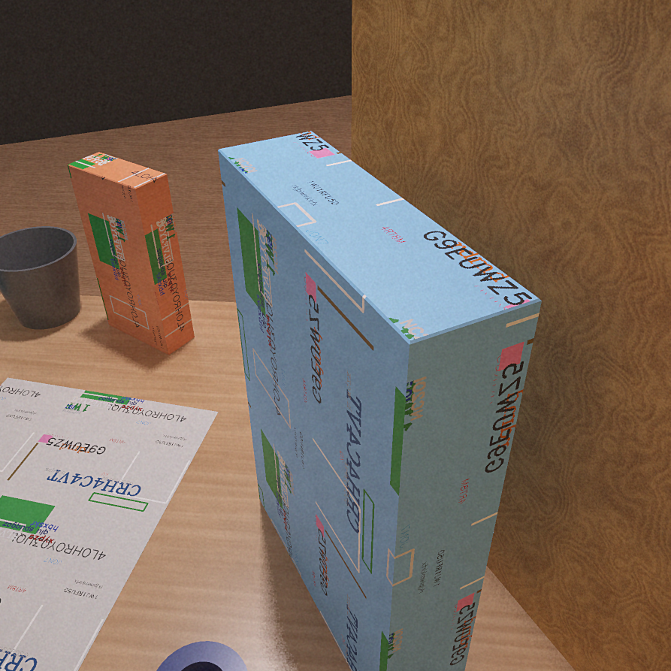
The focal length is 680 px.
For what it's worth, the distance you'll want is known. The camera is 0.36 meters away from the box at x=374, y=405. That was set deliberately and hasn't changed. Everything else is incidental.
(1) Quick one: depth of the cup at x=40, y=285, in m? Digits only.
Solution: 0.913
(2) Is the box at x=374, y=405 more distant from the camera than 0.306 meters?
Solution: yes
